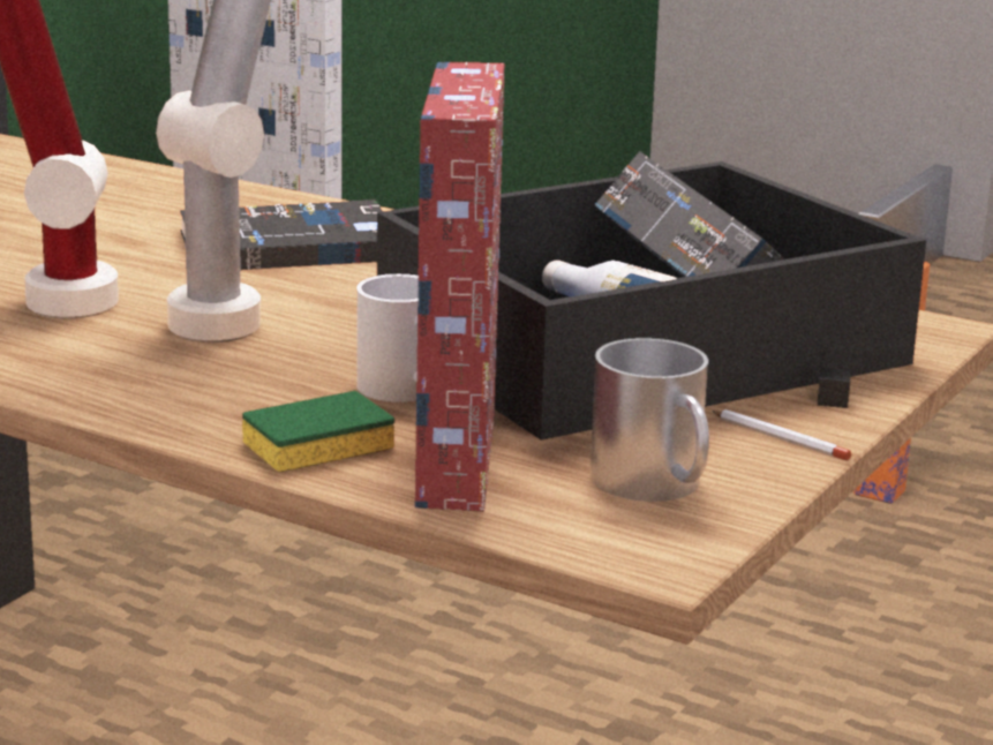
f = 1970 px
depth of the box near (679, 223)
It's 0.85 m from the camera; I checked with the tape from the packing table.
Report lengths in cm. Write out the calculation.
Distance from the camera ≈ 85.0 cm (your figure)
There's nothing to calculate: the depth is 85.0 cm.
